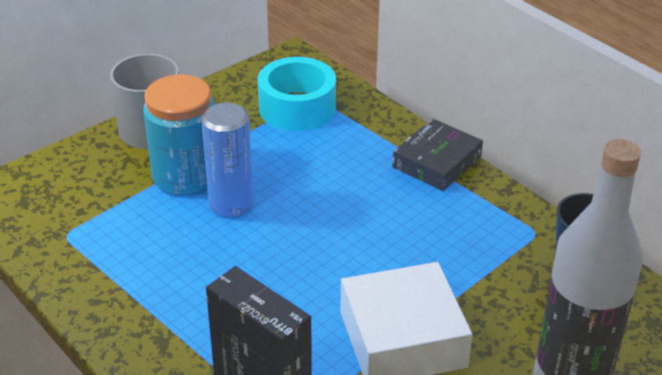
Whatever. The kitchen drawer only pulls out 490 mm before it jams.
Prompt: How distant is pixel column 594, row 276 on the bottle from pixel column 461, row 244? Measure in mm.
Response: 318 mm

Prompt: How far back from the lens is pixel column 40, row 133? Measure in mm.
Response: 1496 mm

